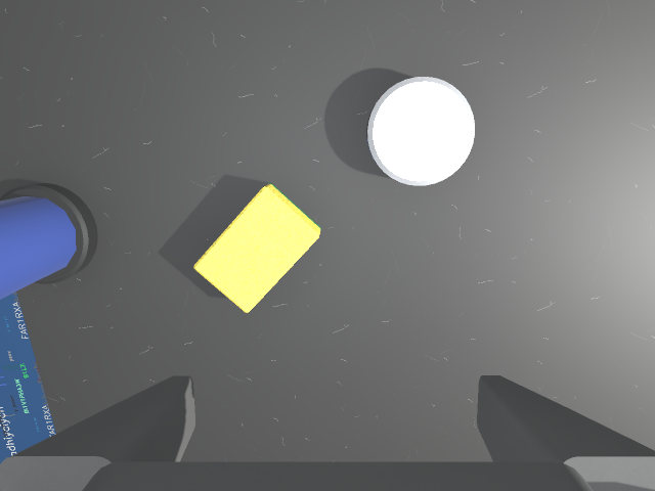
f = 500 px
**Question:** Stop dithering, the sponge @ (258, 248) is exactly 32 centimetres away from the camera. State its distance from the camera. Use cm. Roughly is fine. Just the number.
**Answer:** 32

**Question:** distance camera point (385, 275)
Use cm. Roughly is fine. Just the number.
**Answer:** 35

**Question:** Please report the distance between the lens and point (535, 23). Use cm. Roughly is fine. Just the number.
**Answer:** 31

